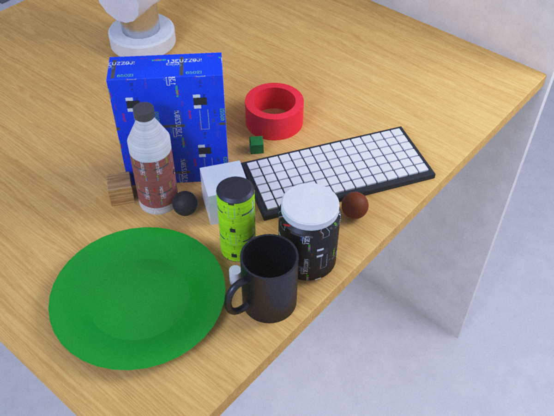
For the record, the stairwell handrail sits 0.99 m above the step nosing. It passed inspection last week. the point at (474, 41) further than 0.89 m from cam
yes
